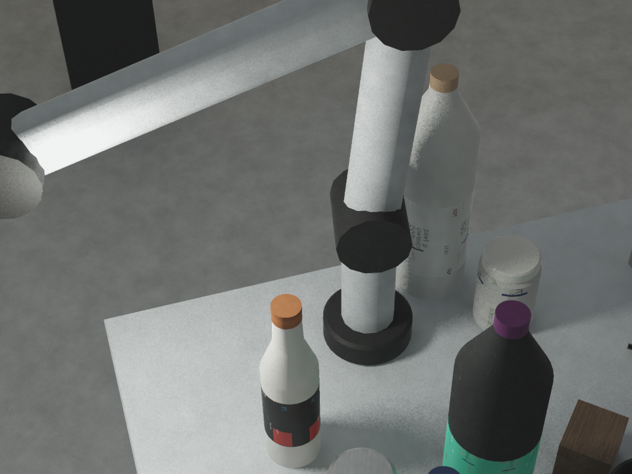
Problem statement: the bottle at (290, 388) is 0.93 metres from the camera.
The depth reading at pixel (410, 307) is 1.11 metres.
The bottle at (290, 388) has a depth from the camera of 0.93 metres.
